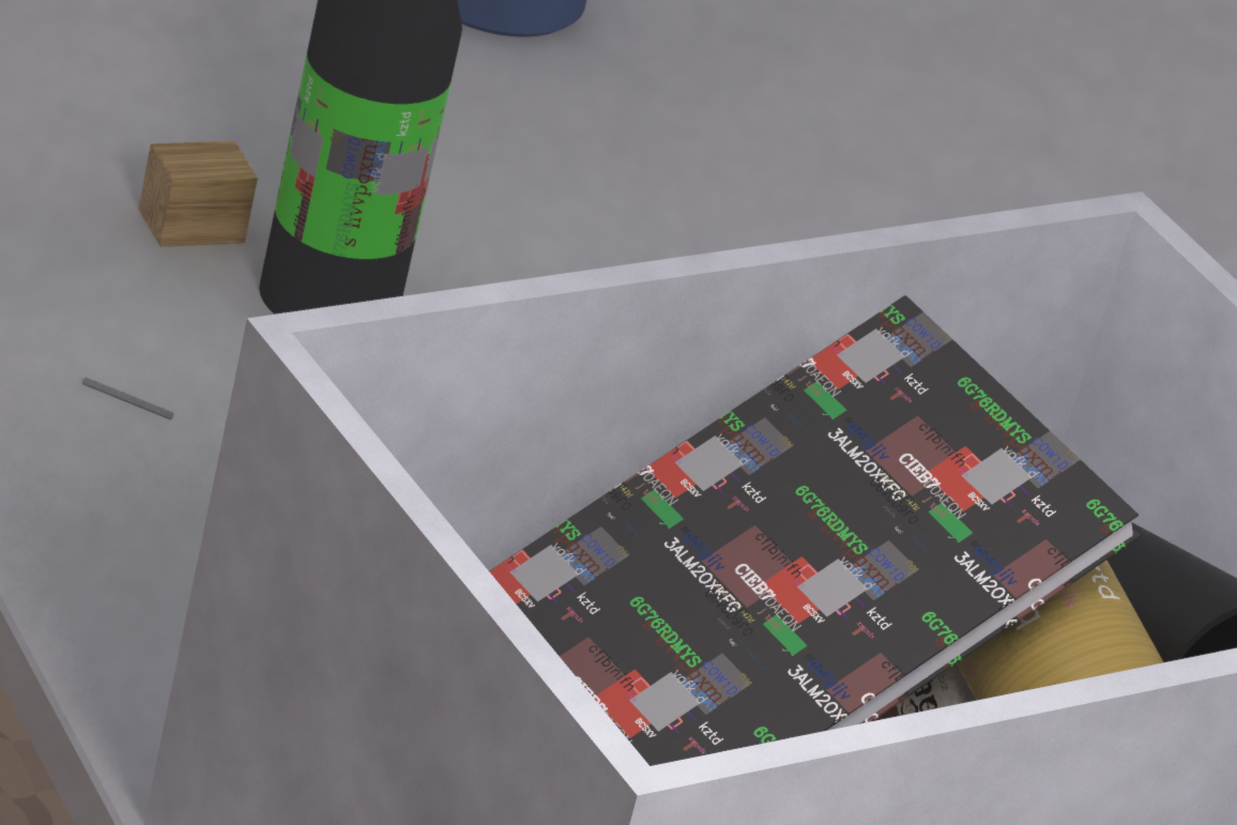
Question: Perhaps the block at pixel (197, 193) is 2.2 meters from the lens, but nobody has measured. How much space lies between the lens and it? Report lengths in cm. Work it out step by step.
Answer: Actual size ≈ 4.9 cm
Endpoints: (141, 195), (254, 191)
Size in pixels = √((254 - 141)² + (195 - 191)²) = 113 px
Focal length ≈ 5070 px
Distance = focal length × actual size / size in pixels = 5070 × 4.9 / 113 = 219.8 cm
